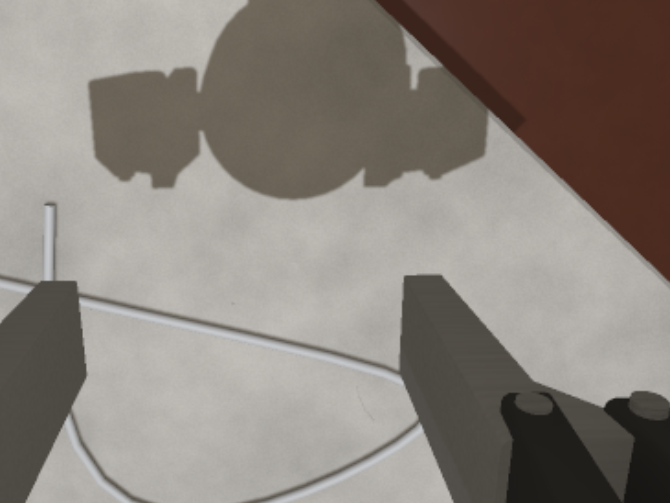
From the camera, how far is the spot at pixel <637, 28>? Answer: 115 cm.
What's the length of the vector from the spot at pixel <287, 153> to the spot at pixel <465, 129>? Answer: 7 cm.
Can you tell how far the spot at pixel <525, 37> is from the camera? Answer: 114 cm.
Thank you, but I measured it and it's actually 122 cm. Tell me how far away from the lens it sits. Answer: 122 cm.
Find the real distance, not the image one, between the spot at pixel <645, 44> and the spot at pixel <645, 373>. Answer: 112 cm.
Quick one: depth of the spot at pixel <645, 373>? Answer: 31 cm.
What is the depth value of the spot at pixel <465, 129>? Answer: 26 cm.
